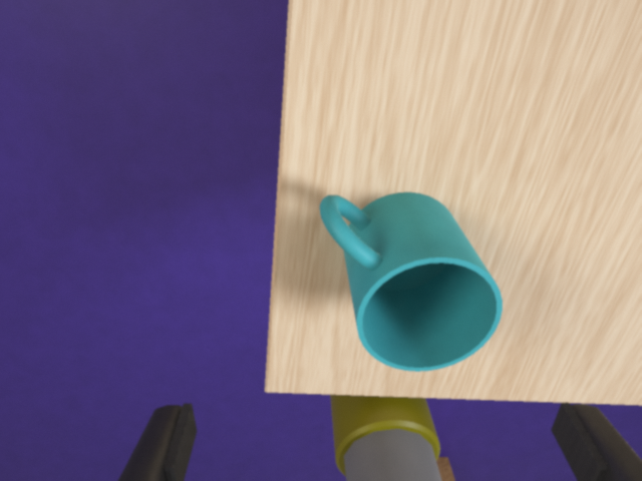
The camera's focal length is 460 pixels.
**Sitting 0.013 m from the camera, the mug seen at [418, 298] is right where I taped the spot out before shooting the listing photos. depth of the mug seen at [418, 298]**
0.013 m can't be right. It looks like about 0.308 m.

